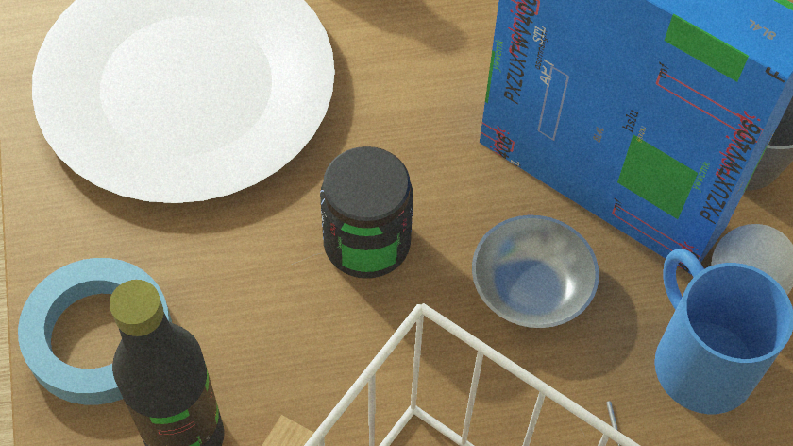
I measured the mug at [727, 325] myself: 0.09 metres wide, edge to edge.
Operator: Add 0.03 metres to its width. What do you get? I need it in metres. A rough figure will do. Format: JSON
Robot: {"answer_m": 0.12}
